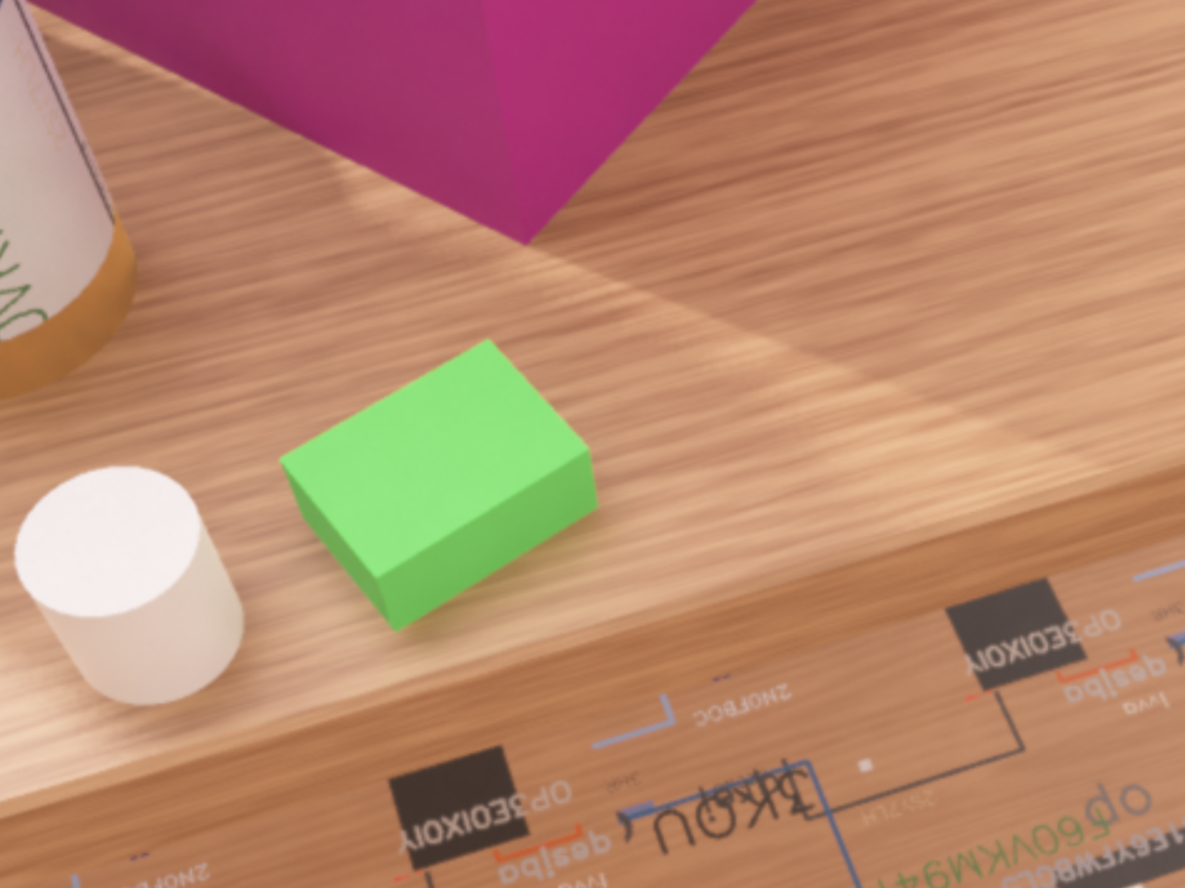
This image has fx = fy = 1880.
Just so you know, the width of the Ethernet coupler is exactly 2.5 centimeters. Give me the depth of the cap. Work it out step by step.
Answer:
True size ≈ 2.8 cm
Edge pixels: (53, 625), (212, 546)
Size in the image = √((212 - 53)² + (625 - 546)²) = 178 px
Depth = focal length × true size / size in the image = 1880 × 2.8 / 178 = 29.6 cm
